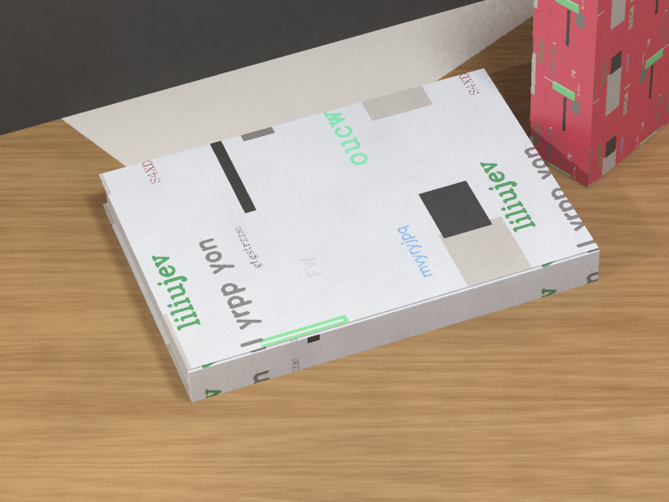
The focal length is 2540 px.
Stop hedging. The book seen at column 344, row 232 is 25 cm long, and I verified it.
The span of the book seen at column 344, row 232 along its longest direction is 25 cm.
